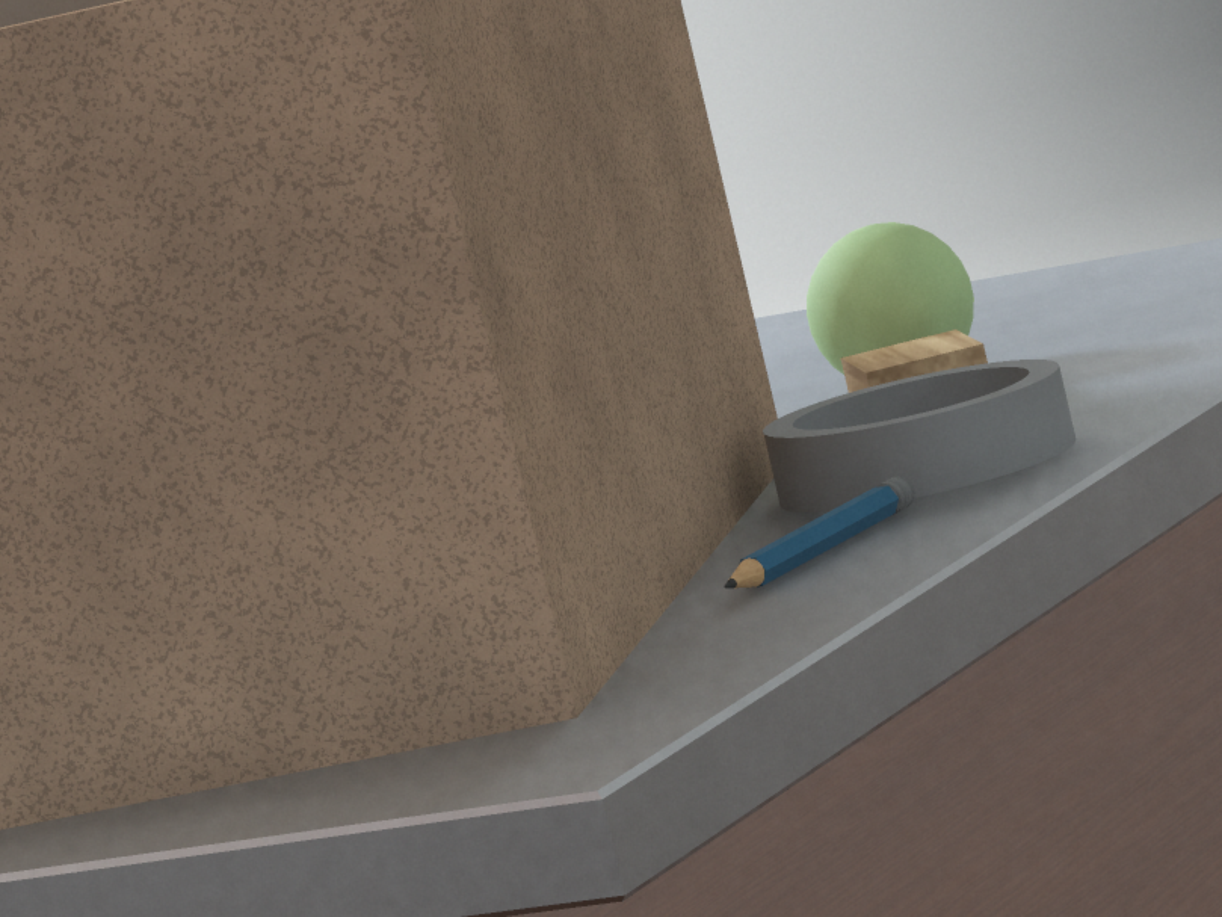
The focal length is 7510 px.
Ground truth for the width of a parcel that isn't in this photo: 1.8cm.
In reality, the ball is 5cm wide.
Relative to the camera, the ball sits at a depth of 253cm.
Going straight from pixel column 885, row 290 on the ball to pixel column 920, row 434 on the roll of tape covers 22cm.
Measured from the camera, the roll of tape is 231cm away.
